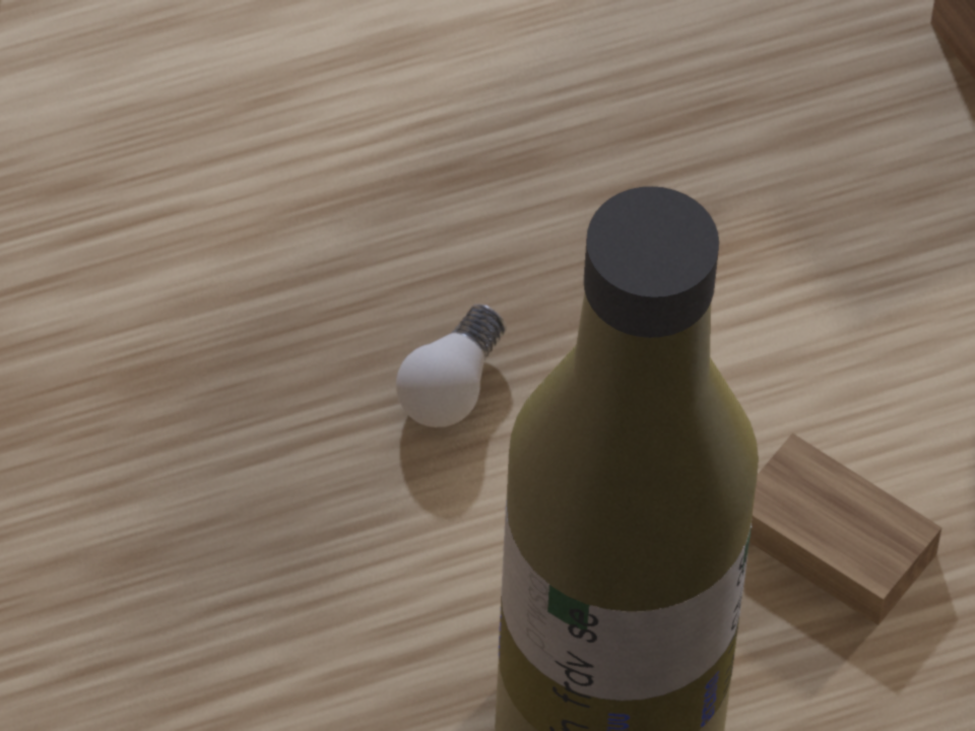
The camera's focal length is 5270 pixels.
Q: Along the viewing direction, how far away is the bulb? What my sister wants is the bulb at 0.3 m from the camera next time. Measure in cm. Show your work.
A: Real size ≈ 1.8 cm
Edges: (419, 347), (480, 377)
Size in the image = √((480 - 419)² + (377 - 347)²) = 68 px
Distance = focal length × real size / size in the image = 5270 × 1.8 / 68 = 139.5 cm
